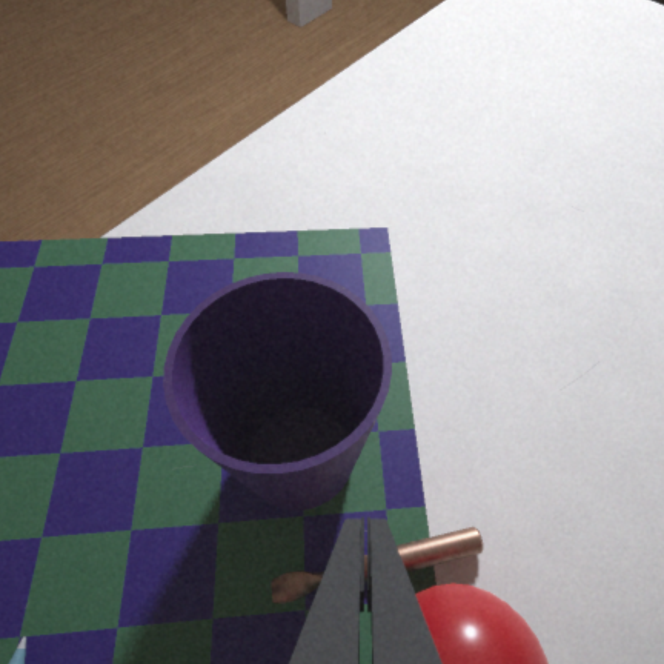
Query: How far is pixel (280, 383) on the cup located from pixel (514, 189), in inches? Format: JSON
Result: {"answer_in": 9}
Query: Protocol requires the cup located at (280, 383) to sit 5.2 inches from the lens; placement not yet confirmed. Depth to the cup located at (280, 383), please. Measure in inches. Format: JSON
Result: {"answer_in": 10.5}
